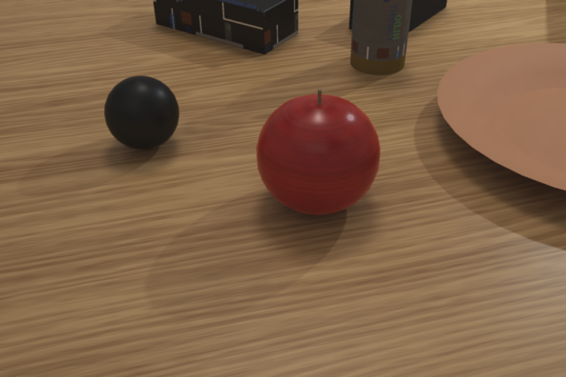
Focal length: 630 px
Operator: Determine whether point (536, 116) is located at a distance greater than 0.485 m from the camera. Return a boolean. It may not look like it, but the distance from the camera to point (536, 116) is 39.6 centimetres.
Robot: false
